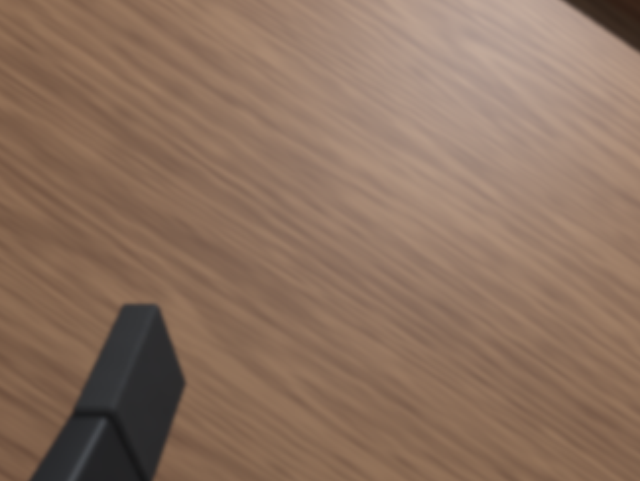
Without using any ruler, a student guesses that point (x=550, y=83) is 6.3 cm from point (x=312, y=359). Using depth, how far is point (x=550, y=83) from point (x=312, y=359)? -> approx. 11.1 cm
